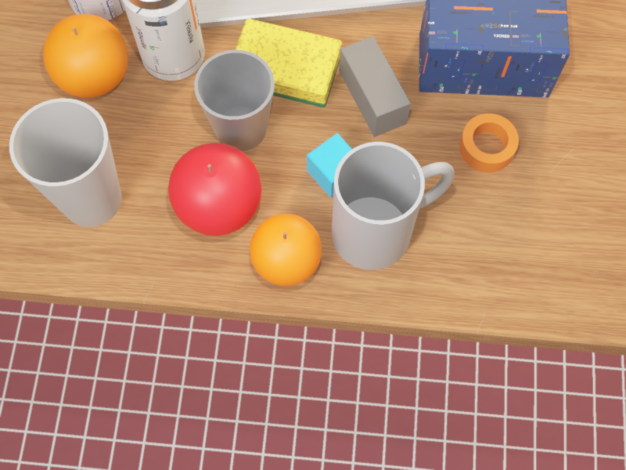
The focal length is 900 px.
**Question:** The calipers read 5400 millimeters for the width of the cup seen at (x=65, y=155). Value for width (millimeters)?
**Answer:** Roughly 72 millimeters. The 5400 millimeters figure must have the wrong number or unit.

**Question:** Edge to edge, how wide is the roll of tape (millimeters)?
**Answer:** Probably around 49 millimeters.

